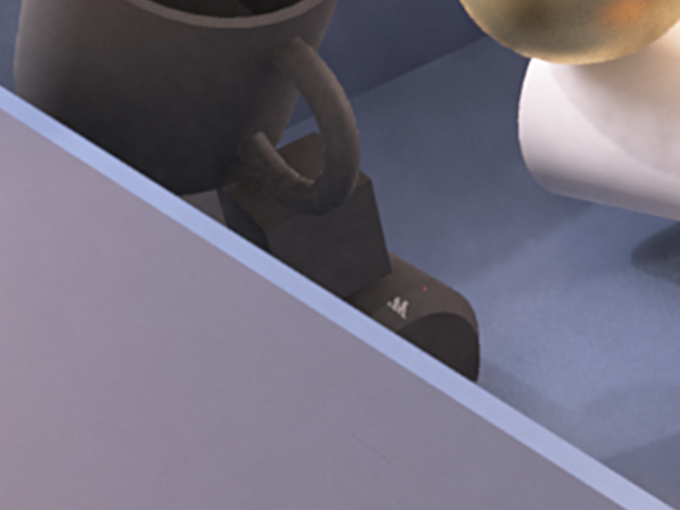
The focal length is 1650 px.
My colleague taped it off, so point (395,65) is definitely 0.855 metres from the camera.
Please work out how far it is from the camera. No need to estimate: it's 0.855 metres.
